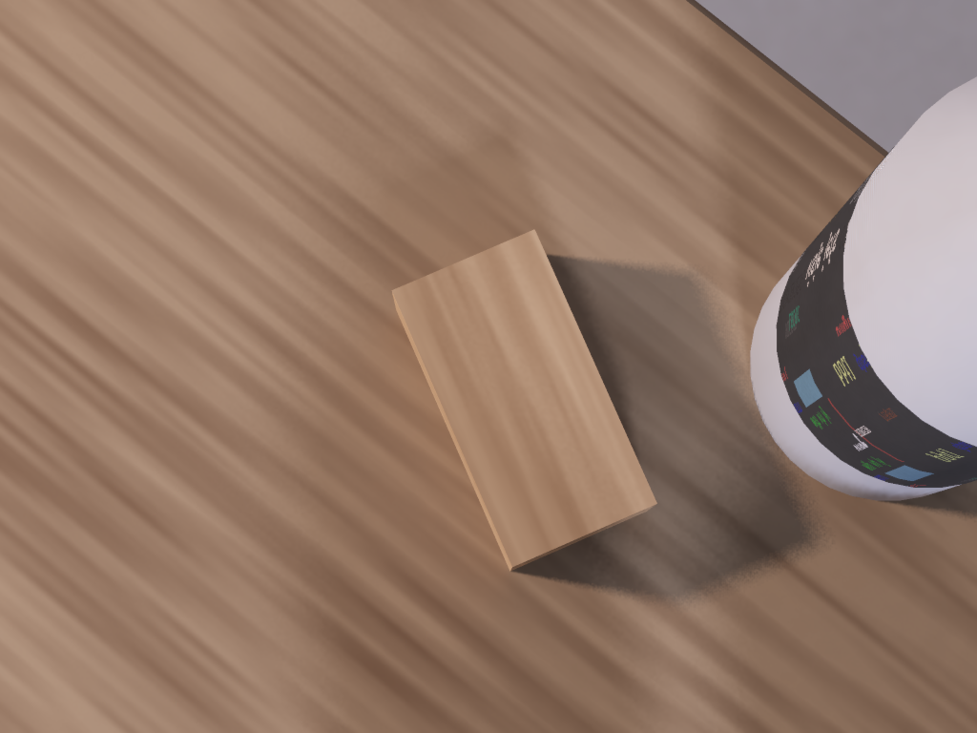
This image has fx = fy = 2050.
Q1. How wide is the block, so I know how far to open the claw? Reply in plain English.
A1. Around 3.3 cm across.

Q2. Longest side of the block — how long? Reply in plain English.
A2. It measures roughly 6.3 cm.

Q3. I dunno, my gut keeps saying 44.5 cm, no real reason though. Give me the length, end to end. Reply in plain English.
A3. That's around 6.3 cm.

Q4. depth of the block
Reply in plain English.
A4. Roughly 42.6 cm.

